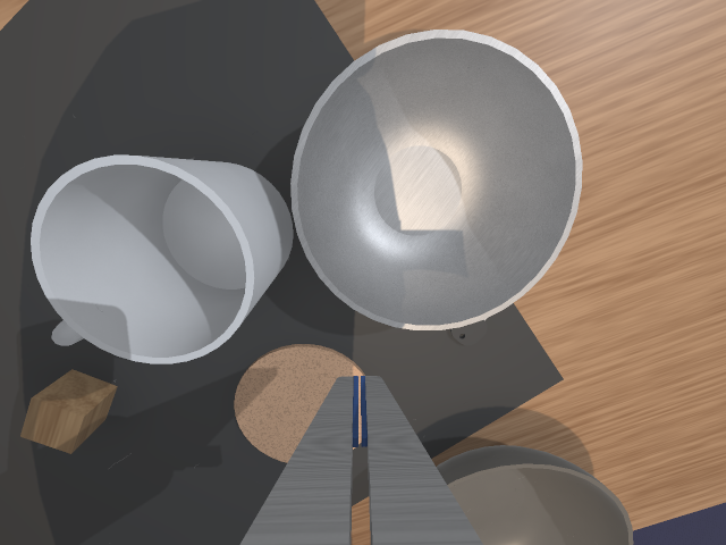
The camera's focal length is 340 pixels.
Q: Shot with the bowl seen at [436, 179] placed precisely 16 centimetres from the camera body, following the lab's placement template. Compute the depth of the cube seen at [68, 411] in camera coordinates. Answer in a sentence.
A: The camera is 16.5 centimetres from the cube seen at [68, 411].
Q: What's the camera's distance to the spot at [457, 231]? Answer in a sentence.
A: The camera is 16.6 centimetres from the spot at [457, 231].
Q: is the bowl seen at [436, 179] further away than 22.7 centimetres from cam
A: no
